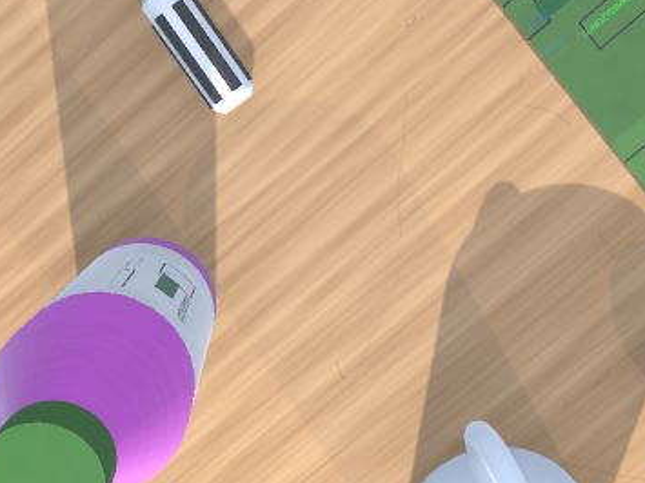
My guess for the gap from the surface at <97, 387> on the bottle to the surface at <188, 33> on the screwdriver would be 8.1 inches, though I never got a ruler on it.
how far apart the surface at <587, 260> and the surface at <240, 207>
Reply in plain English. The distance is about 5.9 inches.
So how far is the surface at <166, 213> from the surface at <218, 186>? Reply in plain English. 1 inch
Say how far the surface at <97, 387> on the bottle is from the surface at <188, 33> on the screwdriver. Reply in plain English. They're about 6 inches apart.
